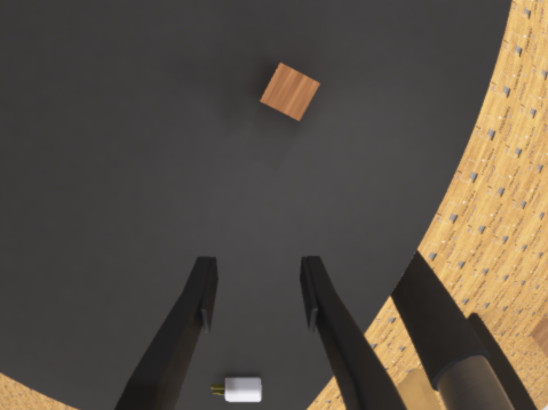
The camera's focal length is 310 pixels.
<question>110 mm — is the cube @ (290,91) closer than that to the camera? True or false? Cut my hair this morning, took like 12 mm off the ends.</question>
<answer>False</answer>
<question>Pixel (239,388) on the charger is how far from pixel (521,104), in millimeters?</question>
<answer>Roughly 1328 mm in a straight line.</answer>
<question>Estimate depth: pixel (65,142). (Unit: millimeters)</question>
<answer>It's roughly 200 mm from the lens.</answer>
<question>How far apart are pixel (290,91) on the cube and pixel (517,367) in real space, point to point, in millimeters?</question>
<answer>Just about 2759 mm.</answer>
